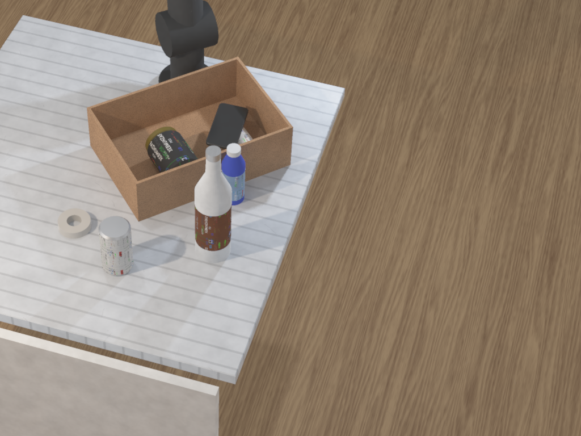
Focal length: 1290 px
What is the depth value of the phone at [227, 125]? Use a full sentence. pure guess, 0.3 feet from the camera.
Relative to the camera, the phone at [227, 125] sits at a depth of 9.5 feet.
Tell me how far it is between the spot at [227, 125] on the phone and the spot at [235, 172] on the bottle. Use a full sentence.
Between the spot at [227, 125] on the phone and the spot at [235, 172] on the bottle, the distance is 0.6 feet.
